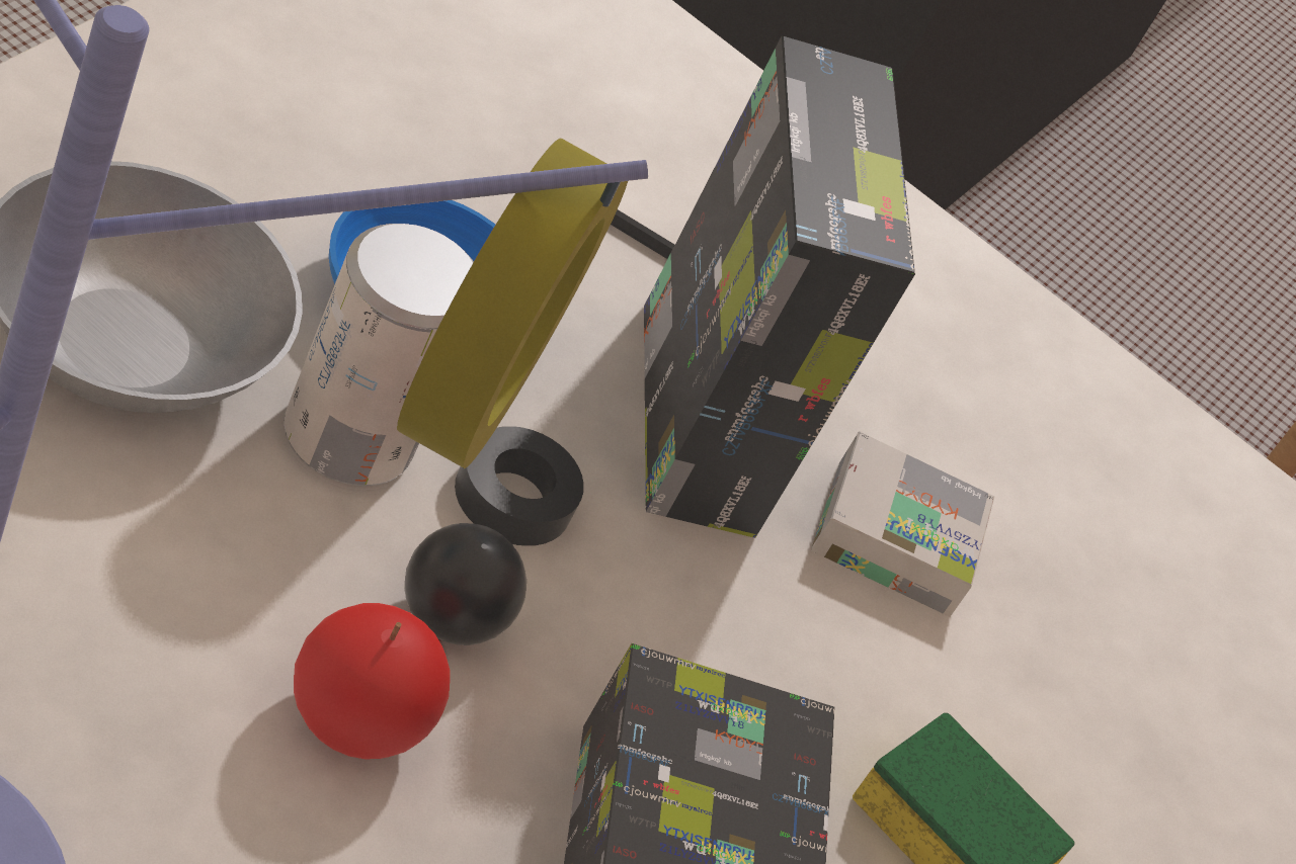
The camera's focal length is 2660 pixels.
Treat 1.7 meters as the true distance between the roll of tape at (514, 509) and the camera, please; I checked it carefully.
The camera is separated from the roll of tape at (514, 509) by 1.7 meters.
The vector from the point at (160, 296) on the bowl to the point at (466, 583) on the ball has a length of 0.3 meters.
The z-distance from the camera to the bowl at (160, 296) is 1.7 meters.
